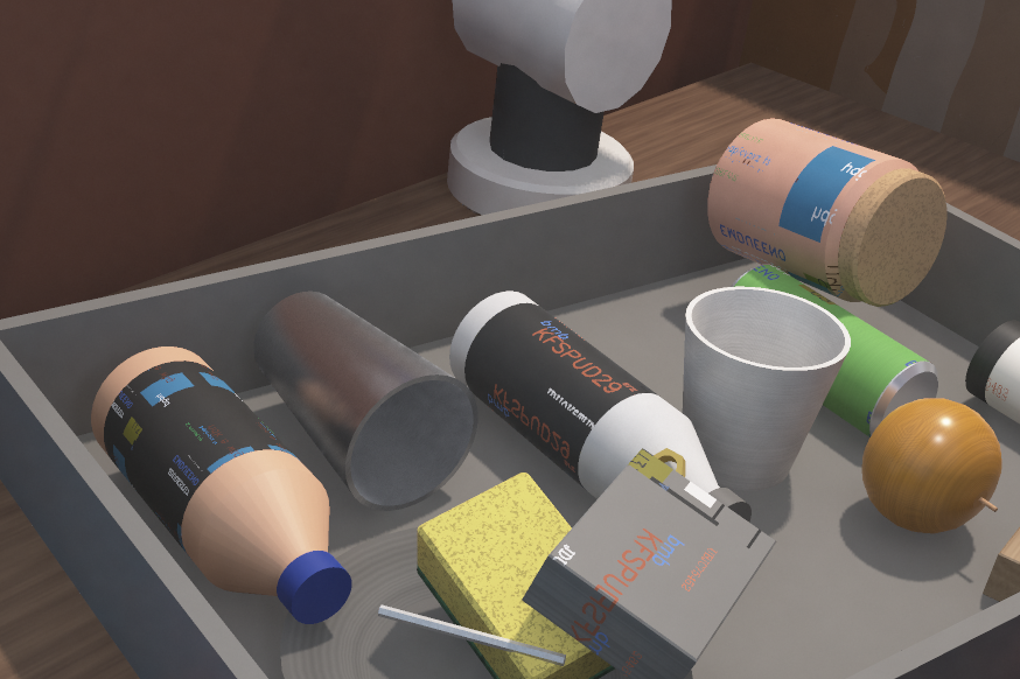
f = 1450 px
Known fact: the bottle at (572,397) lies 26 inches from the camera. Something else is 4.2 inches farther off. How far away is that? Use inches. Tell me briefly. It works out to 30.2 inches.
